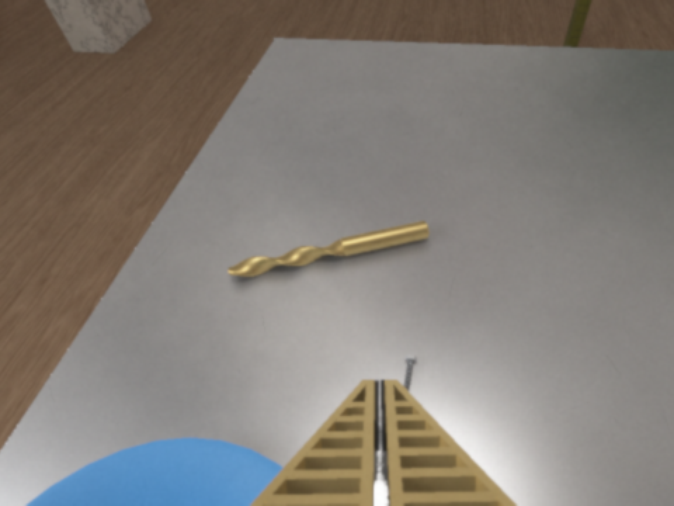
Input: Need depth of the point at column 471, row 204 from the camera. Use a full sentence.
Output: The camera sees the point at column 471, row 204 at a depth of 26.3 centimeters.
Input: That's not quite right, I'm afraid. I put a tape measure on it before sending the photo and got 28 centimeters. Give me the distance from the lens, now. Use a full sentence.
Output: Measured from the camera, the point at column 471, row 204 is 28 centimeters away.
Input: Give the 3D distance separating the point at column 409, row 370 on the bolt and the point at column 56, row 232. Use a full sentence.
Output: Going straight from the point at column 409, row 370 on the bolt to the point at column 56, row 232 covers 168.8 centimeters.
